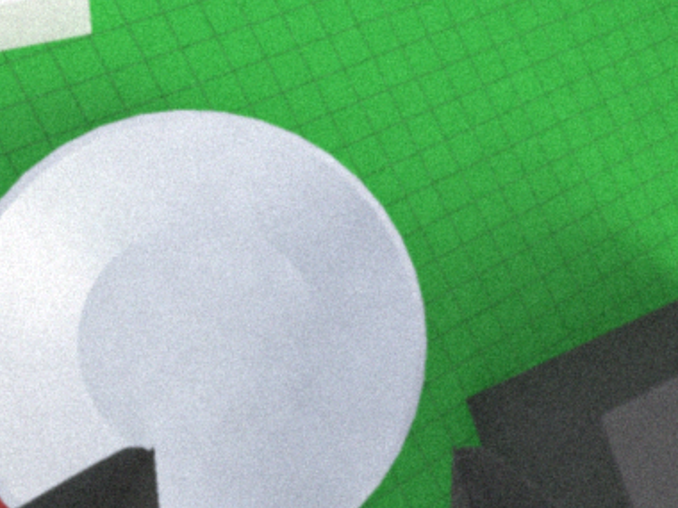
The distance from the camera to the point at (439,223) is 263 mm.
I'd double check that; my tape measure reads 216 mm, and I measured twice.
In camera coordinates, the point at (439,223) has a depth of 216 mm.
